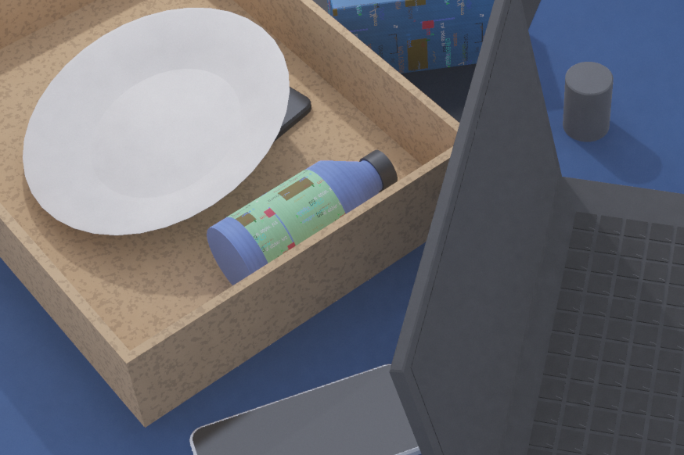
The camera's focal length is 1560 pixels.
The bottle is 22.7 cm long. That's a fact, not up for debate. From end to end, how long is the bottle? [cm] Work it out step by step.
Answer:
Physical size ≈ 22.7 cm (given)
So the length is 22.7 cm.
